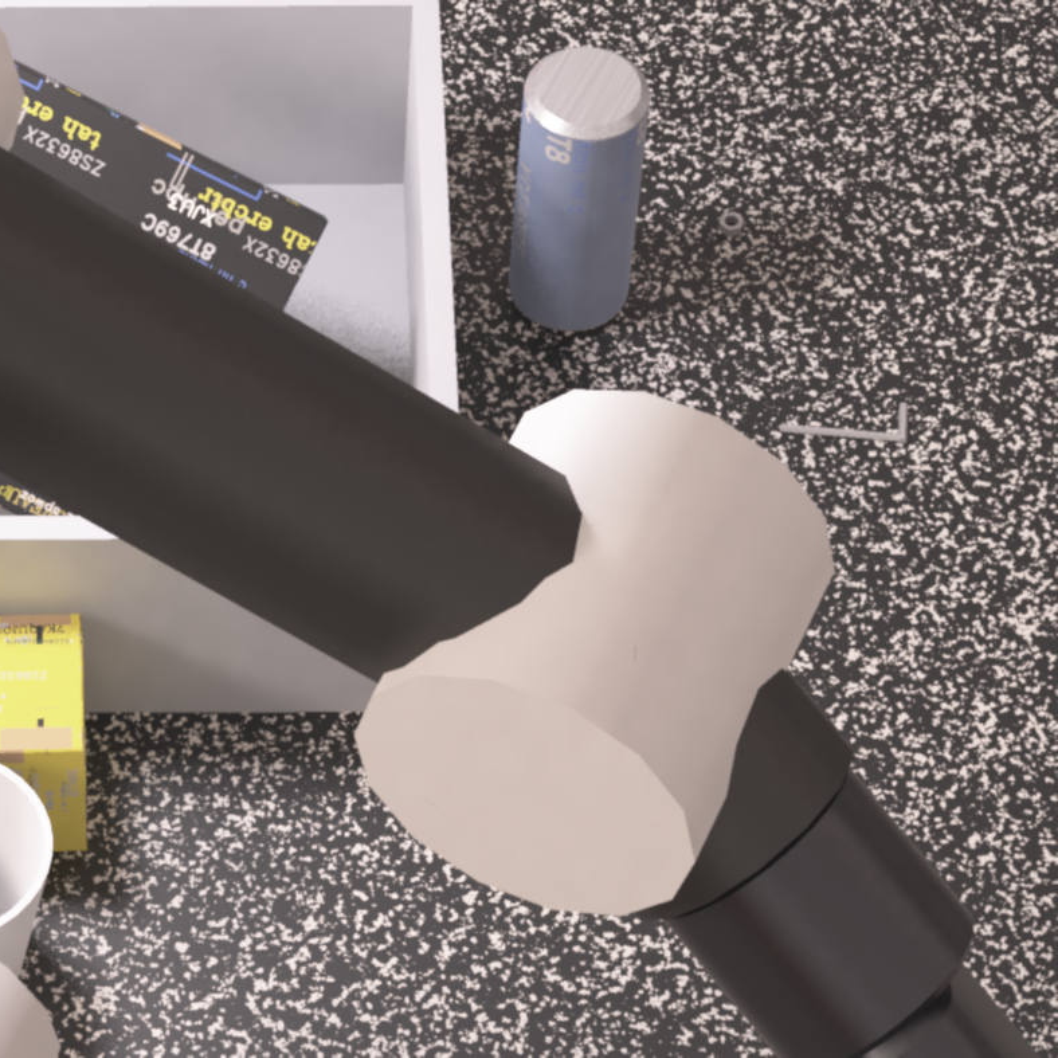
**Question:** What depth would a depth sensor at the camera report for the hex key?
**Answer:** 2.06 m.

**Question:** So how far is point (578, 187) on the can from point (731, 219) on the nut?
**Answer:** 0.14 m.

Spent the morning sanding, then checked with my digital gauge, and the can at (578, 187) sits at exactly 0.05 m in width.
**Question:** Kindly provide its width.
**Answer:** 0.05 m.

